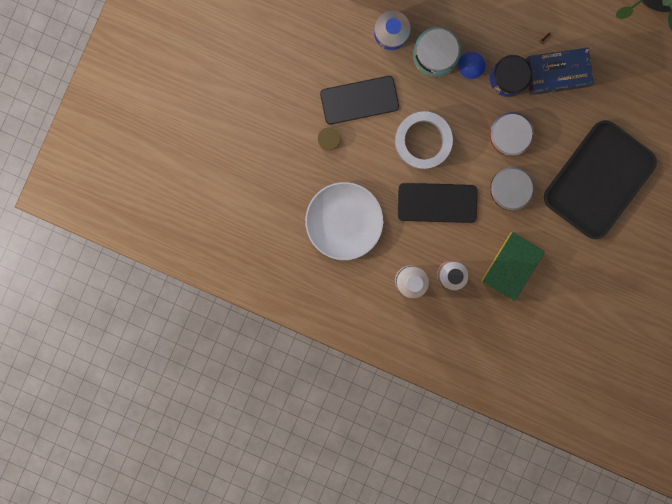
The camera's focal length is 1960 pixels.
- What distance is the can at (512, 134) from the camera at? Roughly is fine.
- 382 cm
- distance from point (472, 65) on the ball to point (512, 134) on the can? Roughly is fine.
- 16 cm
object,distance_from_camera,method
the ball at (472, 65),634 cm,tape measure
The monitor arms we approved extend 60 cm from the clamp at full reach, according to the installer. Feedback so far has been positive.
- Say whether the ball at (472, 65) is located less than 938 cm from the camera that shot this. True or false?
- true
